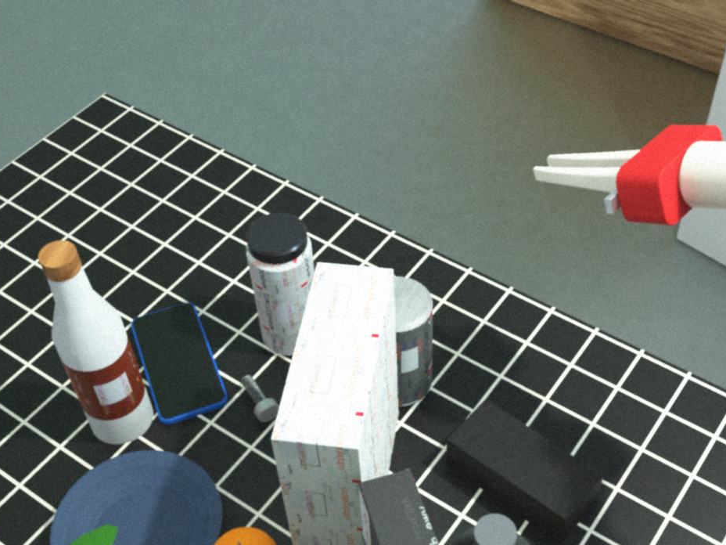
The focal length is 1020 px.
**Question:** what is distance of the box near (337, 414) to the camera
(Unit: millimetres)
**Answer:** about 738 mm

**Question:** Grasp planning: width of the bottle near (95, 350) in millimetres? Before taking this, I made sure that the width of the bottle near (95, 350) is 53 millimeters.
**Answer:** 53 mm

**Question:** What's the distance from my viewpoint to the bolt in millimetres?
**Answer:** about 896 mm

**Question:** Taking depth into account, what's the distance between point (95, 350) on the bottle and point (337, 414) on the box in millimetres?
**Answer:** about 233 mm

